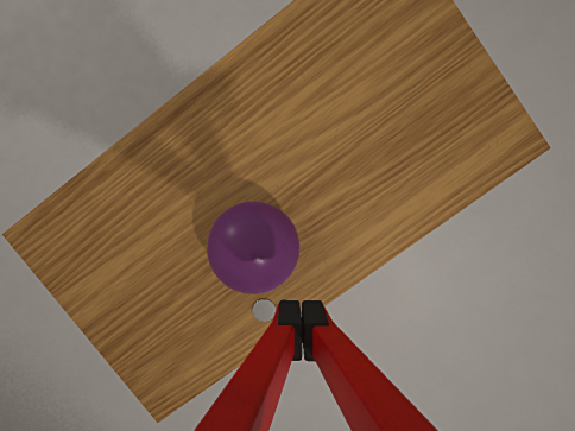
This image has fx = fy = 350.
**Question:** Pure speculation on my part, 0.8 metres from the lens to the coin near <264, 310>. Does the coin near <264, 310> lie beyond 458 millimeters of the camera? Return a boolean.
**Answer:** false

